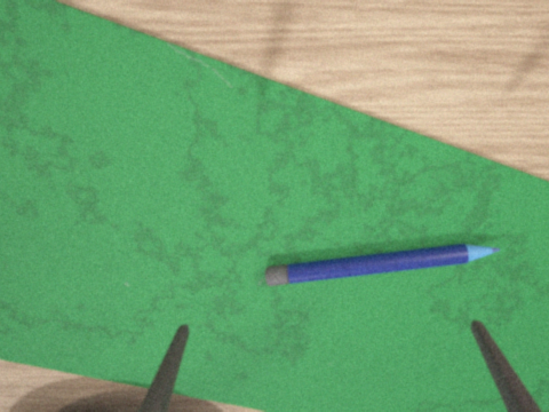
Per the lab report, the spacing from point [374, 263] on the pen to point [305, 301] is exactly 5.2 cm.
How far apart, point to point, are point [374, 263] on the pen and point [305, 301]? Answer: 5.2 cm.
